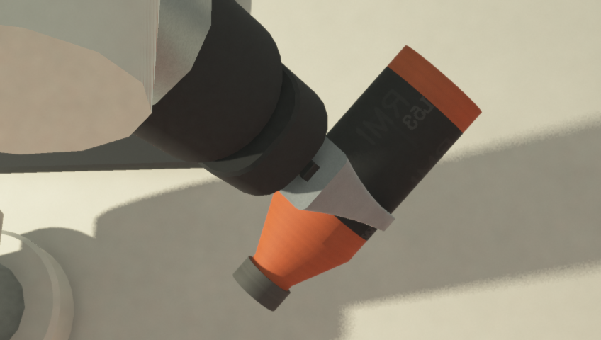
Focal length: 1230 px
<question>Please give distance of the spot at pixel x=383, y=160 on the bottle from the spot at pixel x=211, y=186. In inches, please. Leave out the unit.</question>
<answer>14.6</answer>
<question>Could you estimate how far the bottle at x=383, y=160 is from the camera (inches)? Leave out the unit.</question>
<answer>24.8</answer>
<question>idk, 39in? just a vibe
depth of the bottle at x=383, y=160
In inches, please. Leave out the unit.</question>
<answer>24.8</answer>
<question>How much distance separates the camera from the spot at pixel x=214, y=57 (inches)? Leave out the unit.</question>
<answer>17.7</answer>
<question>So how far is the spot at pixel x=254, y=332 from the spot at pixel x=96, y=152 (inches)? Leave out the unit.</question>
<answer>7.9</answer>
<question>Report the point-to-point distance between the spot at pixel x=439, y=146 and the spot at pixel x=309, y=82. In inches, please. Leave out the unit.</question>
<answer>14.5</answer>
